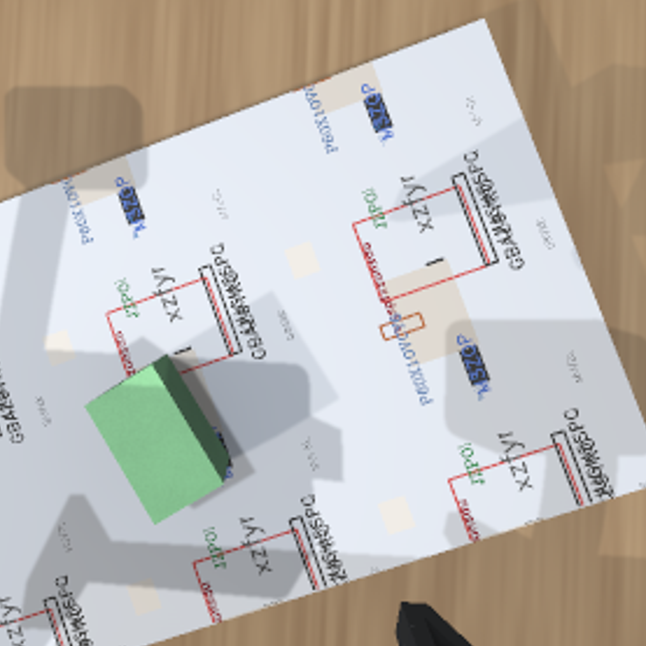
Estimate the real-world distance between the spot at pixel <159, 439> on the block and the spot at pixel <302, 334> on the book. 2.2 inches.
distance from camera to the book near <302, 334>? 8.3 inches.
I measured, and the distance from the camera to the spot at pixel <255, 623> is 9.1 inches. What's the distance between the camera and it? 9.1 inches.
